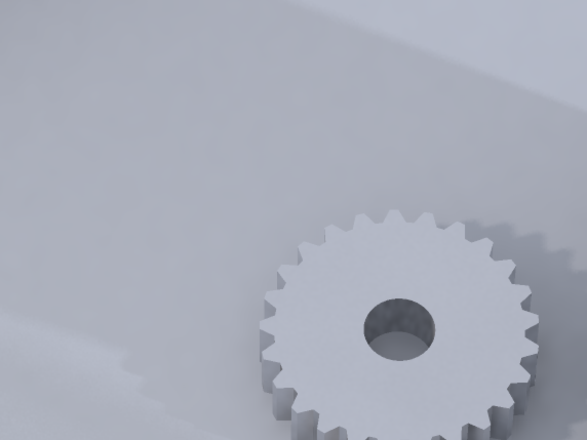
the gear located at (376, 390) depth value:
65.5 cm.
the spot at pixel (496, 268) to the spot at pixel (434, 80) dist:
4 cm.
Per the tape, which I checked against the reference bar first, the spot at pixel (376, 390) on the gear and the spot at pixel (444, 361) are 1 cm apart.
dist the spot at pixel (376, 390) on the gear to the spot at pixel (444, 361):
1 cm.
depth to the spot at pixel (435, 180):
62.6 cm.
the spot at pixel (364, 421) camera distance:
59.6 cm.
